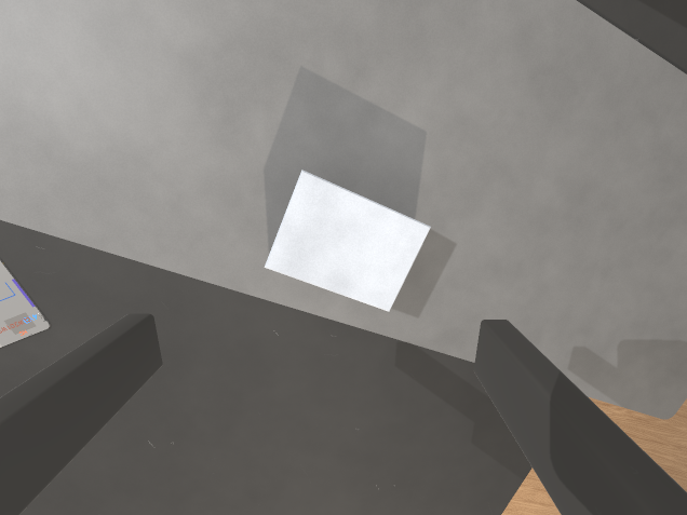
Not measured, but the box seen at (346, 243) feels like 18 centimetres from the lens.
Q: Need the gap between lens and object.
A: 17.8 centimetres.
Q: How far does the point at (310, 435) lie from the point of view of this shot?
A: 24.8 centimetres.
